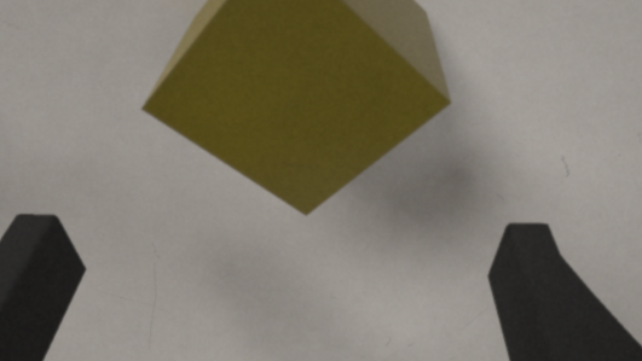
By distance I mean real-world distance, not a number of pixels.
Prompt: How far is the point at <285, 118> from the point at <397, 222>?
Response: 0.069 meters

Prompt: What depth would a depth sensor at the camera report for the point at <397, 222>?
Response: 0.136 meters

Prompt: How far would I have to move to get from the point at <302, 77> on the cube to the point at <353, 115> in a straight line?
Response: 0.01 meters

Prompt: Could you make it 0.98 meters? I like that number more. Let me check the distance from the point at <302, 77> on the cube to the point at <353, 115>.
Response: 0.01 meters

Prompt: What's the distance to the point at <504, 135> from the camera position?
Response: 0.115 meters

